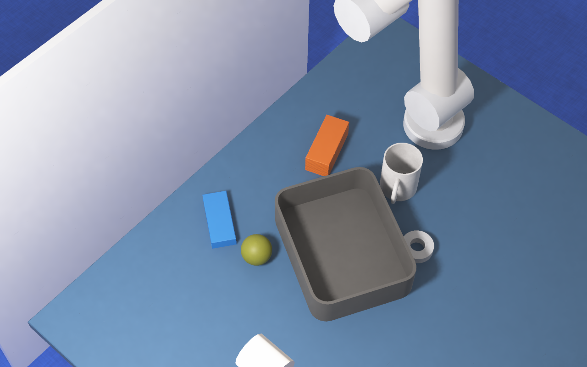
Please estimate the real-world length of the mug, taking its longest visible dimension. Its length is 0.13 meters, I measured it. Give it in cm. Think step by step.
Actual size: about 13.0 cm (given)
So the length is 13.0 cm.
